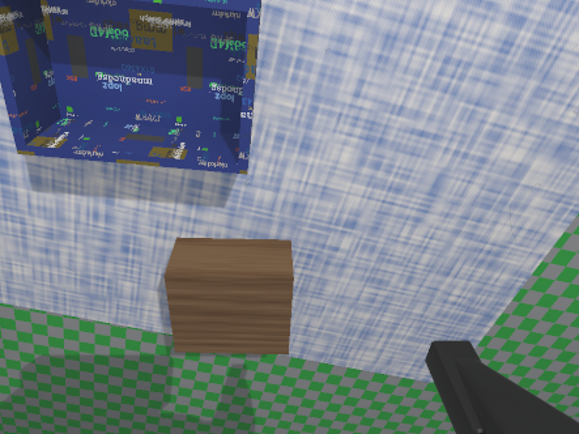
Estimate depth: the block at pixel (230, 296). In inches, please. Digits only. 9.8
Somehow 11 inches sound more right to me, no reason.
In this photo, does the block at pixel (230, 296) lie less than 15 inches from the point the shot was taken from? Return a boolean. true
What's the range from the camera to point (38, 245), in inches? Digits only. 10.8
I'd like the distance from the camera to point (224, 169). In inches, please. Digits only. 8.1
